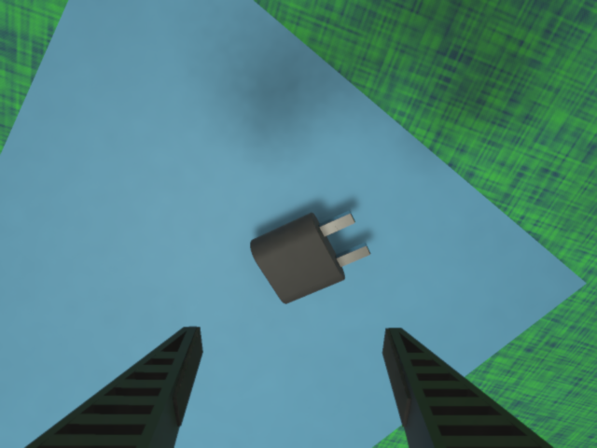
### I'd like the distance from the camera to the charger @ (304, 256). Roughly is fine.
The camera is 0.21 m from the charger @ (304, 256).

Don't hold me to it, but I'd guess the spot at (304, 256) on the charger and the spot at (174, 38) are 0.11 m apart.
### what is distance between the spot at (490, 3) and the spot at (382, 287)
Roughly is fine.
It's about 0.16 m.

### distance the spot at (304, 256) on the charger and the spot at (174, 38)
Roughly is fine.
Straight line: 0.12 m.

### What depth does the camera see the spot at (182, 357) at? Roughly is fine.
Roughly 0.12 m from the viewpoint.

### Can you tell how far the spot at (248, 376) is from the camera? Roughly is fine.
That's 0.27 m.

